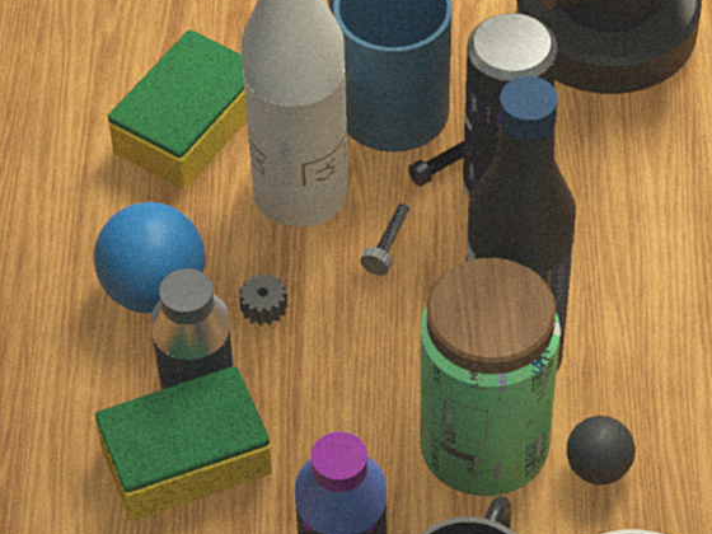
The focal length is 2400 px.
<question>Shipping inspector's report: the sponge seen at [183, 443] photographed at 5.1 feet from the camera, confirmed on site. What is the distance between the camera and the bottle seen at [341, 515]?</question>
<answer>4.8 feet</answer>
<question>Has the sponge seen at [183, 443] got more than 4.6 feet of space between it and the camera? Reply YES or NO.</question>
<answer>YES</answer>
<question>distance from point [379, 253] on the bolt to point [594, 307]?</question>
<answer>0.5 feet</answer>
